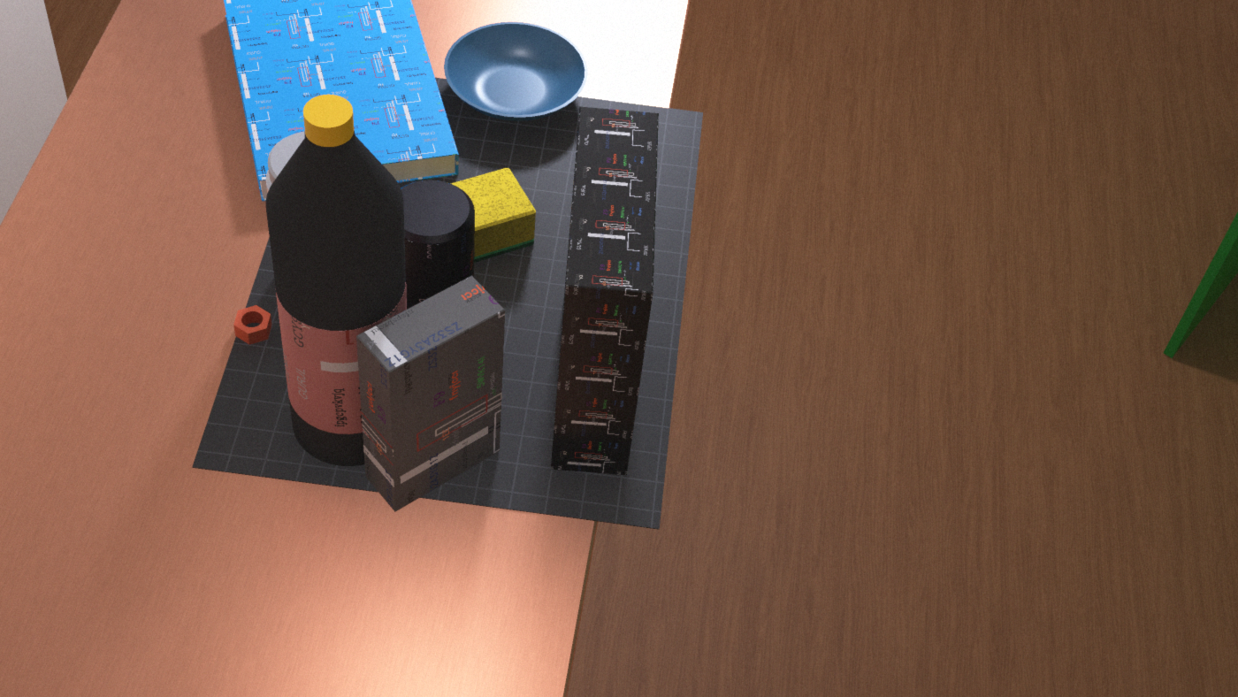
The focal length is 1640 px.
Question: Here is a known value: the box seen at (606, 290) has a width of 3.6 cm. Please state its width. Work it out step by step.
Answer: True size: about 3.6 cm, as given
So the width is 3.6 cm.
